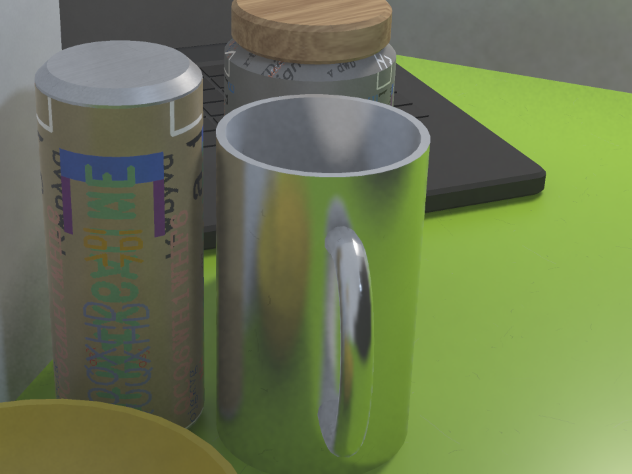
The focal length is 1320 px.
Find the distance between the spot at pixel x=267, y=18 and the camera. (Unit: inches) 19.2 inches
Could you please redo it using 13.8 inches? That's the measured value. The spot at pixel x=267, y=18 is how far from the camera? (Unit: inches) 13.8 inches
